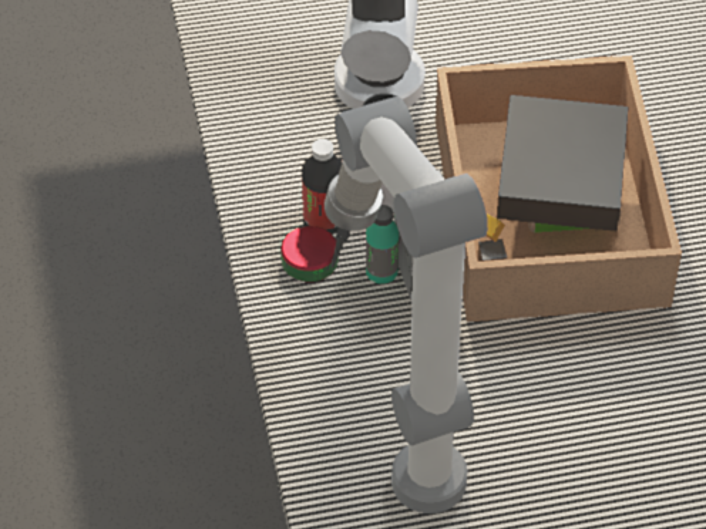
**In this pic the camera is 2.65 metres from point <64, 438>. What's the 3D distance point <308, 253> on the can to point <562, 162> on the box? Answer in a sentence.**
It comes to 0.29 metres.

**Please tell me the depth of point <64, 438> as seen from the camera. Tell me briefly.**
2.65 metres from the camera.

